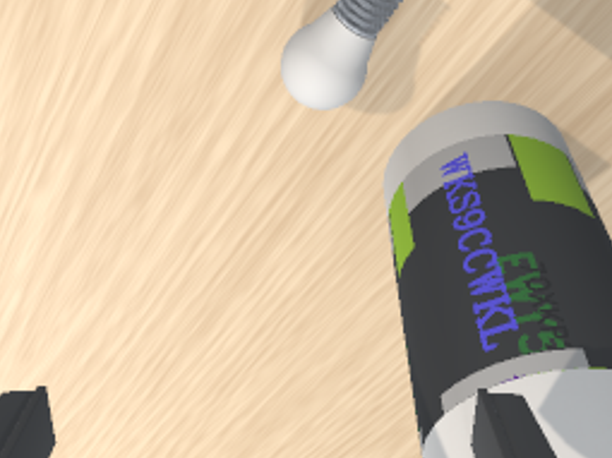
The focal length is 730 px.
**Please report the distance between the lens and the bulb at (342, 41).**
The camera is 6.3 inches from the bulb at (342, 41).

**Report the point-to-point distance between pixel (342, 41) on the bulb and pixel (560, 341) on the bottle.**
Roughly 3 inches in a straight line.

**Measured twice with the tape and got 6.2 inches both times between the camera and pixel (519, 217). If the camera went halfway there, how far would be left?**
Going by the figure you gave, it's 3.1 inches.

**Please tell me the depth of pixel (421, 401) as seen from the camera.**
5.9 inches.

